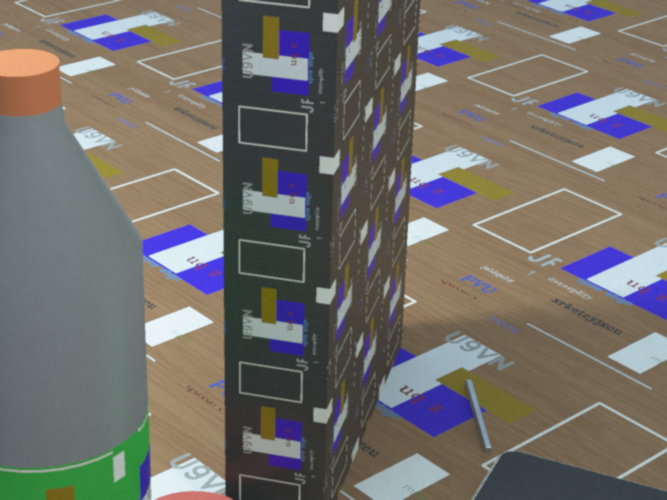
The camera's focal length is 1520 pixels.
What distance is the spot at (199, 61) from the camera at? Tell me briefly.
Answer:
147.1 cm or so.
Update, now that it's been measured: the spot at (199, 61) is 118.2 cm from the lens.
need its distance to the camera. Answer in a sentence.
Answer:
The stated value is 118.2 cm.
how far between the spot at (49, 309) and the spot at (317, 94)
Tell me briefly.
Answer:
15.4 cm
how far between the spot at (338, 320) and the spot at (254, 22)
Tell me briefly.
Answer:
13.7 cm
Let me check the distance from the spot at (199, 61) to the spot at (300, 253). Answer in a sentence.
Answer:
It comes to 60.3 cm.
